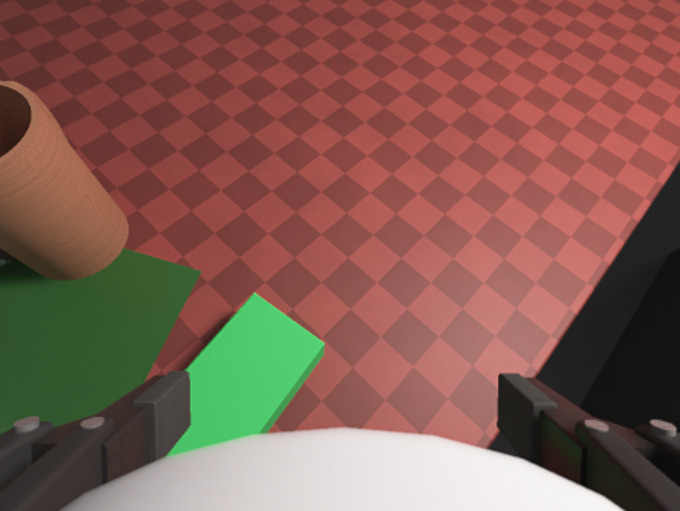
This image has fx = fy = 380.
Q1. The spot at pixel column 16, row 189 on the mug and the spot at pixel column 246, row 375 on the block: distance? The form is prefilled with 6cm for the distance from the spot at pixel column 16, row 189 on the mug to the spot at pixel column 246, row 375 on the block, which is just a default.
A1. 15.9cm

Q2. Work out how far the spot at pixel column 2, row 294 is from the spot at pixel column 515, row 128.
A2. 46.2cm

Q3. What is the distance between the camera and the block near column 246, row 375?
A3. 22.7cm

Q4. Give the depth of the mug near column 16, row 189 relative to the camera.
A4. 20.4cm

